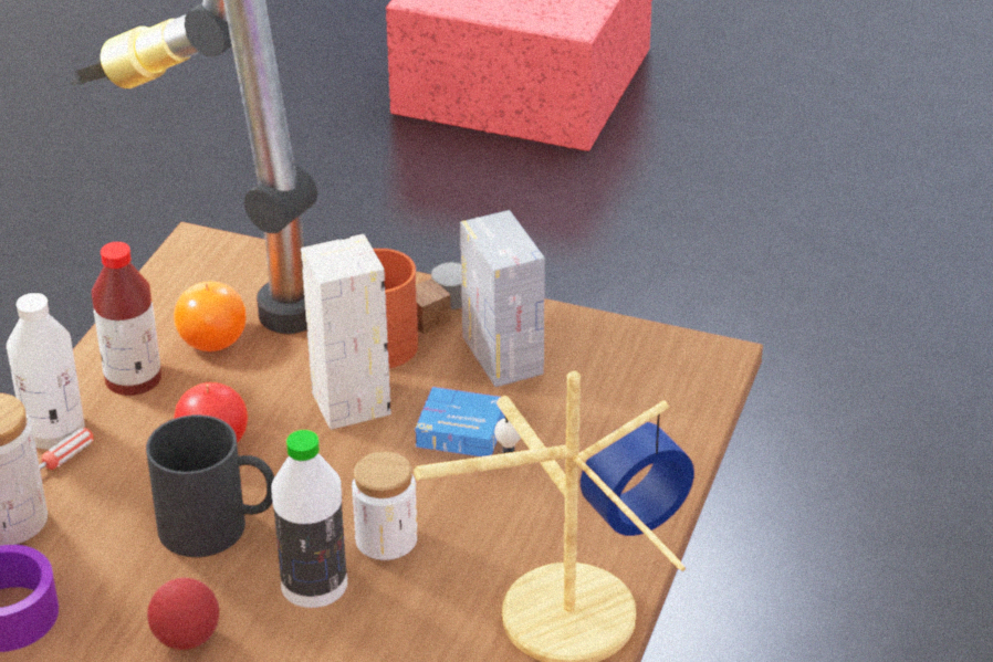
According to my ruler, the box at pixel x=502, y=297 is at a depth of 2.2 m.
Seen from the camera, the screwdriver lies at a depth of 2.15 m.
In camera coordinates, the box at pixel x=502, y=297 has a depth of 2.2 m.
